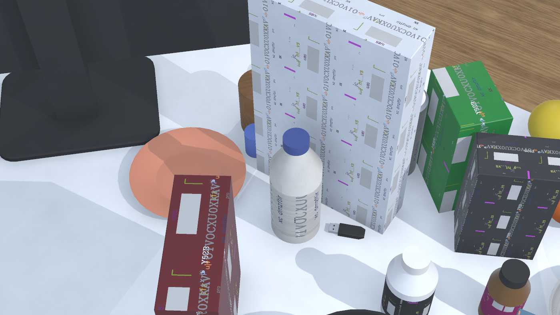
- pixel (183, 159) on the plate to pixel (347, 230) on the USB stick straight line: 9.6 inches
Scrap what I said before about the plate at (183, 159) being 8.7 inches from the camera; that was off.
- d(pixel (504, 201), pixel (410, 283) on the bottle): 5.7 inches
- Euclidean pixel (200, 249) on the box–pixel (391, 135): 9.6 inches
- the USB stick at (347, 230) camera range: 38.9 inches
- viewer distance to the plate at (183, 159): 42 inches
